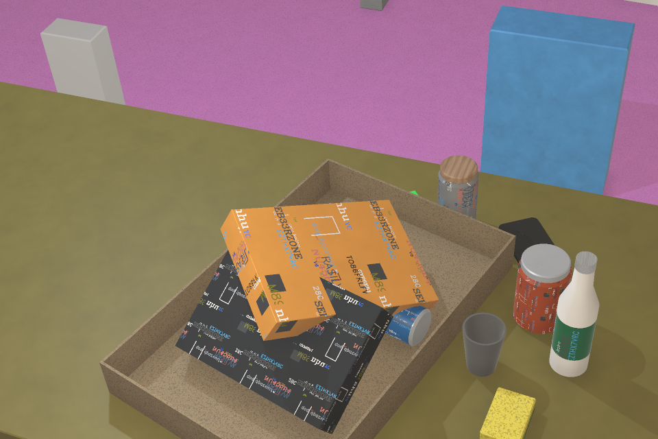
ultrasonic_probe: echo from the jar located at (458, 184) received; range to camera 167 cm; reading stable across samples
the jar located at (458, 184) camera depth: 167 cm.
